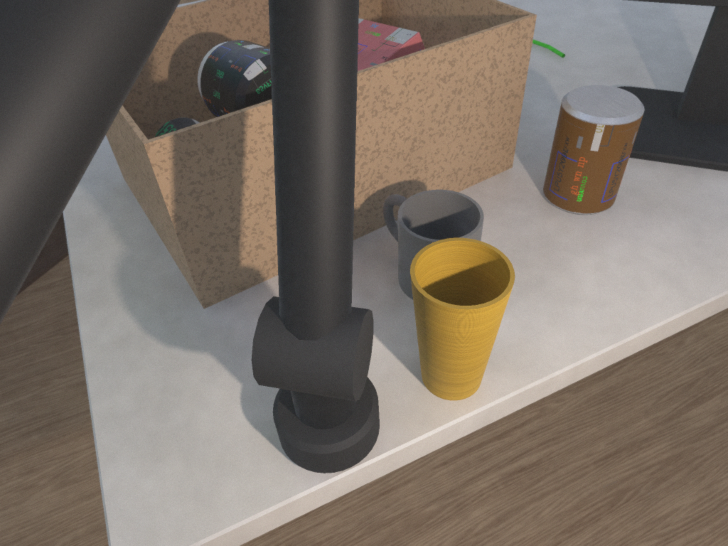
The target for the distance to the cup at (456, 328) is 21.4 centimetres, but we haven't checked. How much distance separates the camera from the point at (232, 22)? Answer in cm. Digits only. 63
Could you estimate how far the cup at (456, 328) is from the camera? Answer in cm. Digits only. 35.4
